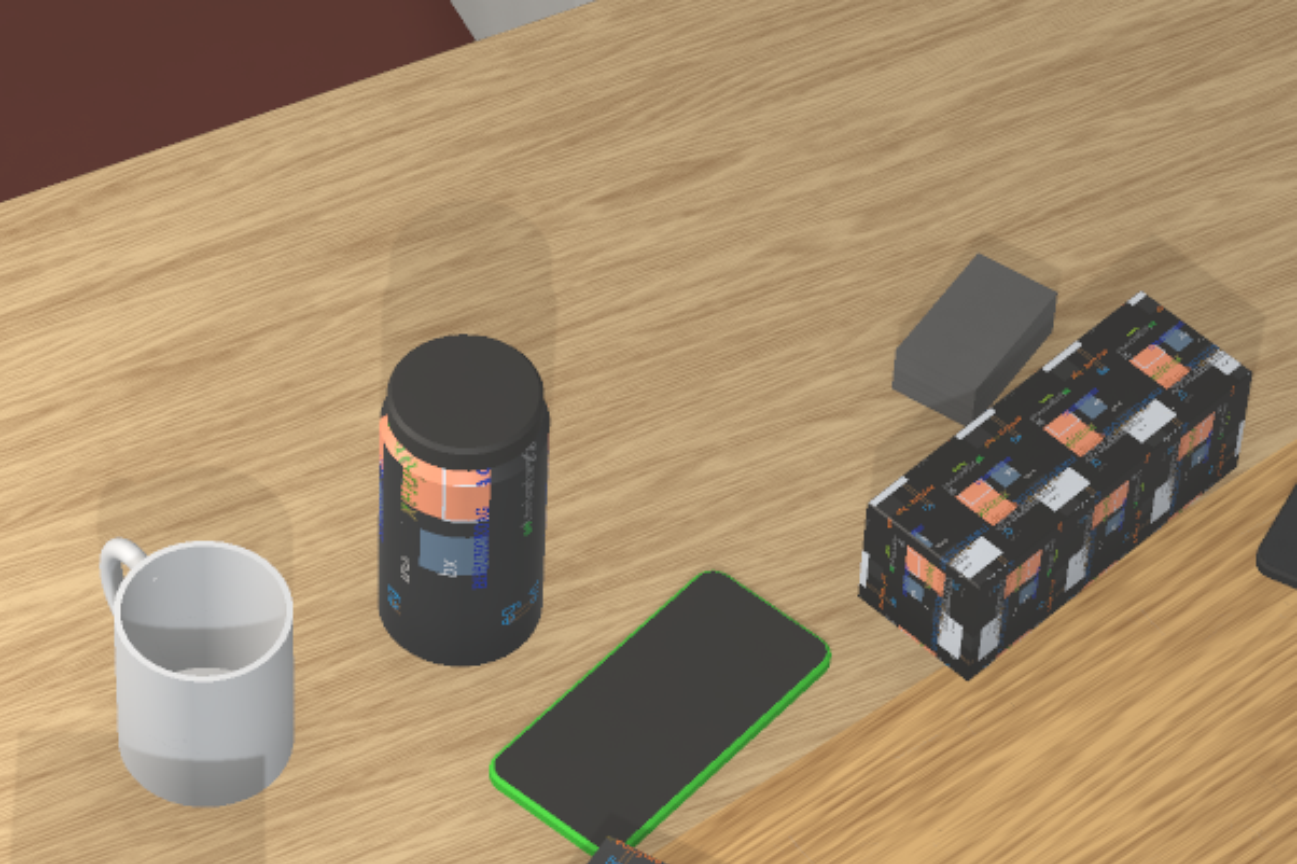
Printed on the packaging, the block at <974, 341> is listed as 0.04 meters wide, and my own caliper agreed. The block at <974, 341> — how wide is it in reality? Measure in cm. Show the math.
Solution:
Physical size = 4.0 cm (your figure)
No estimate is needed, so the answer is 4.0 cm.
